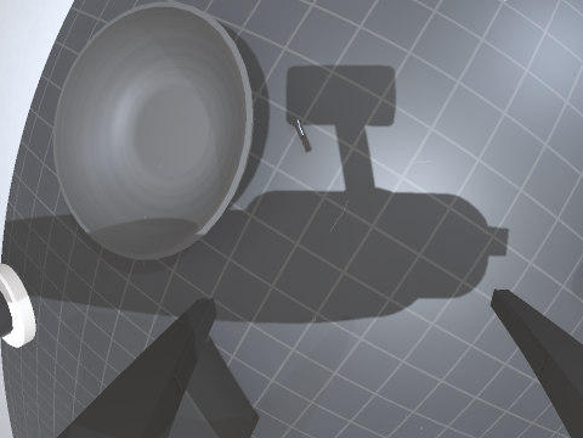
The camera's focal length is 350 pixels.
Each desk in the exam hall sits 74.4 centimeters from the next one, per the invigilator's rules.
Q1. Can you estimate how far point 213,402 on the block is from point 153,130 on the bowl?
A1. about 17.6 centimeters

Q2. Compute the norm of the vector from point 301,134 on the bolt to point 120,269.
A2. about 16.6 centimeters

